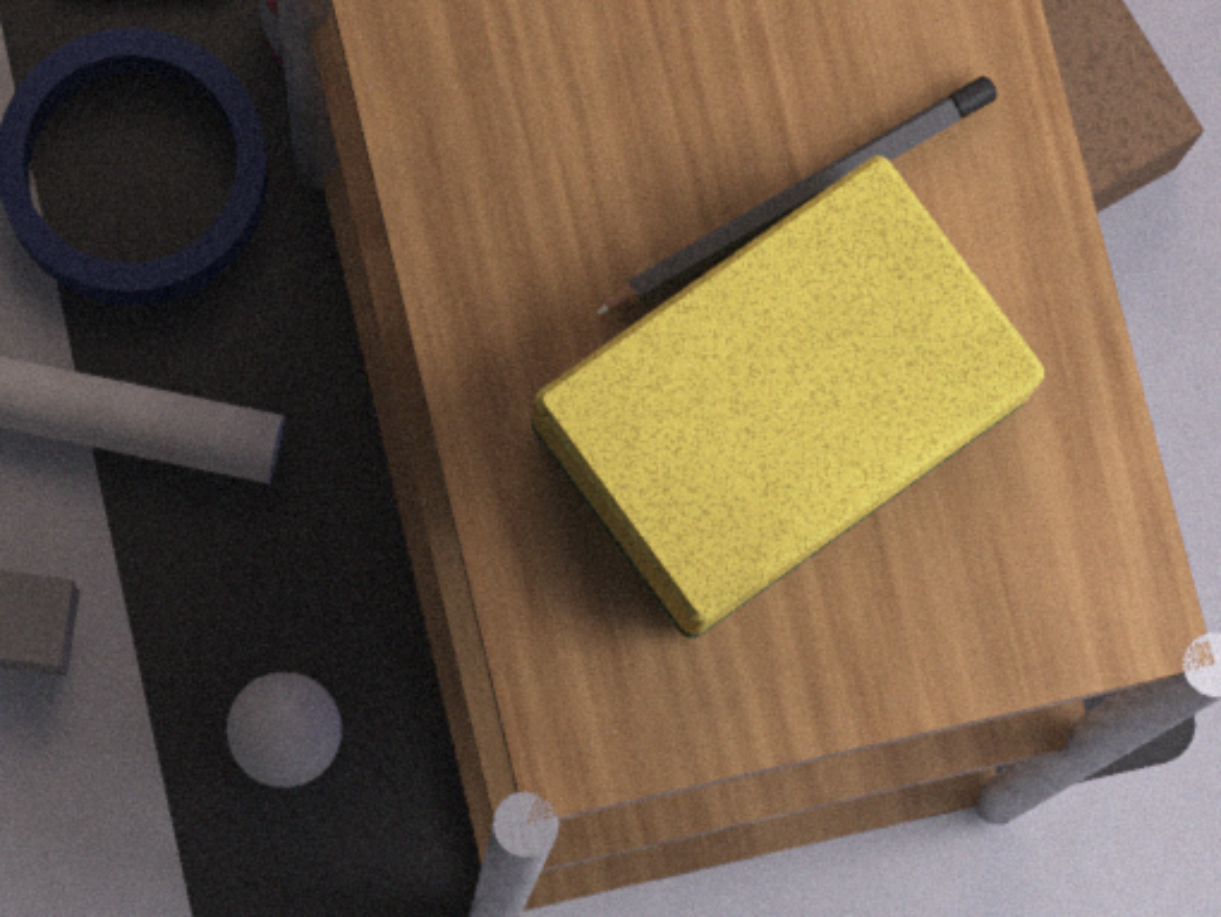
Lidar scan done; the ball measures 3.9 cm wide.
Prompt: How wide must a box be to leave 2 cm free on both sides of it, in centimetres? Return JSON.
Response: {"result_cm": 7.9}

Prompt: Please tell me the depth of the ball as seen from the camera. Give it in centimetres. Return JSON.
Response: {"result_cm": 136.6}

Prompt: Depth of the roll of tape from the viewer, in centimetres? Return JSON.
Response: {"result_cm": 142.6}

